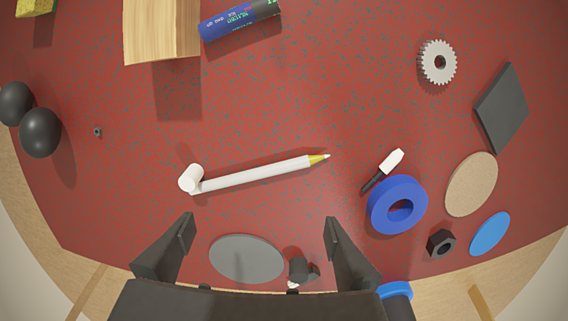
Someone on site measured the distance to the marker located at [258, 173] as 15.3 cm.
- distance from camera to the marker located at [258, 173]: 15.3 cm
